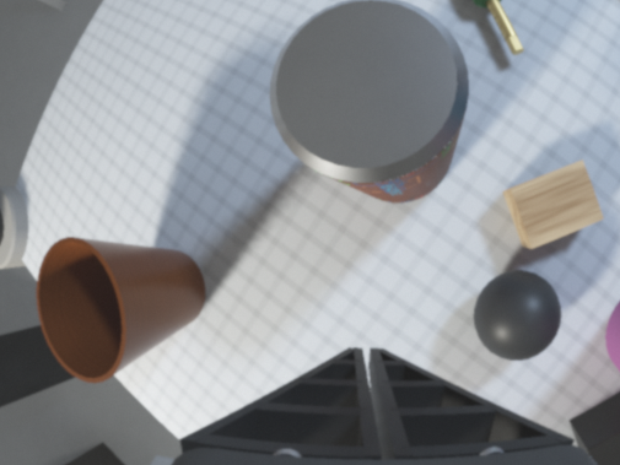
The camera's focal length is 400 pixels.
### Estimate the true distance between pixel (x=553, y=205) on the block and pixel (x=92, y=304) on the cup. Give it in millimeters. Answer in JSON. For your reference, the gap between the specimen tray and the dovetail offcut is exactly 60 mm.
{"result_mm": 292}

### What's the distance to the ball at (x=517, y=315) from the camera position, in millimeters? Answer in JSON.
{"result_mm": 169}

